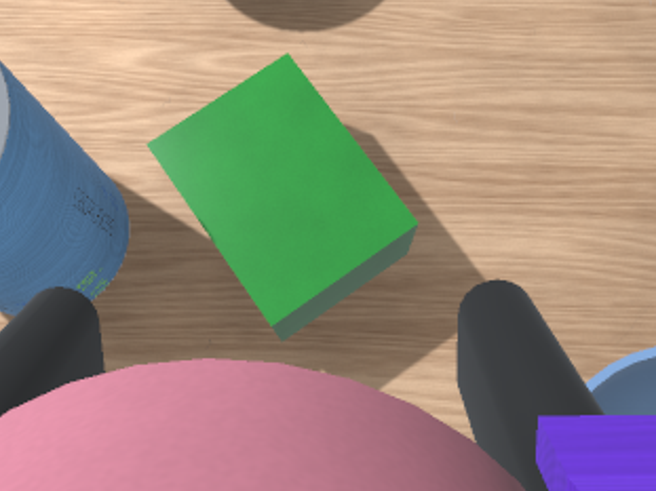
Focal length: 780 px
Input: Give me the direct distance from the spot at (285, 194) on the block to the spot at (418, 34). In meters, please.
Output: Approximately 0.109 m.
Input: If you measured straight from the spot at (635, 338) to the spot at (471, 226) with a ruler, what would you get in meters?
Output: Approximately 0.073 m.
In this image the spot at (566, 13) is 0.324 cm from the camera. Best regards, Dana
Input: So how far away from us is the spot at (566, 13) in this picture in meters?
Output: About 0.324 m, going by the photo. Is 0.324 cm a typo?
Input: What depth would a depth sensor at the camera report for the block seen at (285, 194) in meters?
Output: Approximately 0.259 m.
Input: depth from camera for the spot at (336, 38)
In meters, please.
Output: Approximately 0.324 m.
